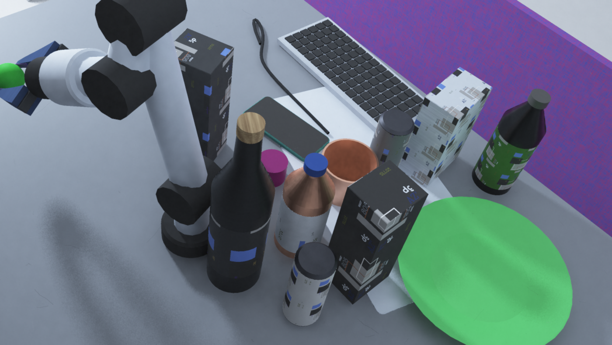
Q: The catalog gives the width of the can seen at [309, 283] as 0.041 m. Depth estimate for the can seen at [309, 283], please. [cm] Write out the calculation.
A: True span = 4.1 cm (from the question)
Endpoints: (289, 279), (328, 289)
Span in pixels = sqrt((328 - 289)^2 + (289 - 279)^2) = 40 px
Focal length: about 640 px
Depth = focal length * true span / span in pixels = 640 * 4.1 / 40 = 65.6 cm
